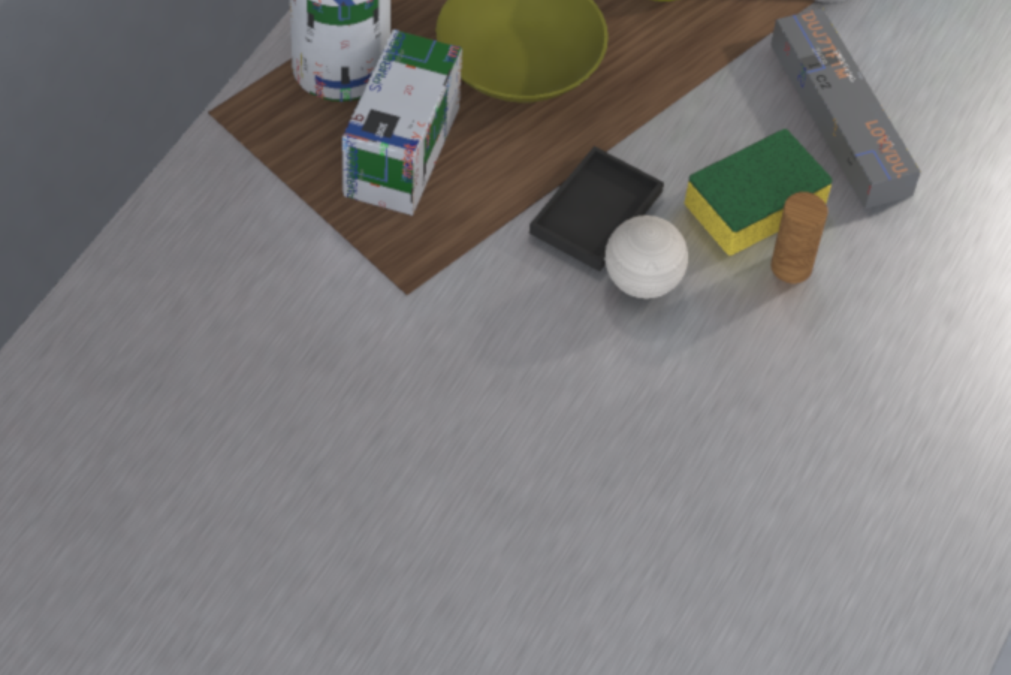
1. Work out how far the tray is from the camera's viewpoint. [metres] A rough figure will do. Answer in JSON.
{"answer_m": 1.9}
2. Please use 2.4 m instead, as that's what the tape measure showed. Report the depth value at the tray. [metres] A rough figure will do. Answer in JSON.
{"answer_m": 2.4}
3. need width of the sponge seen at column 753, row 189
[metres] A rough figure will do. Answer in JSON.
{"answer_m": 0.1}
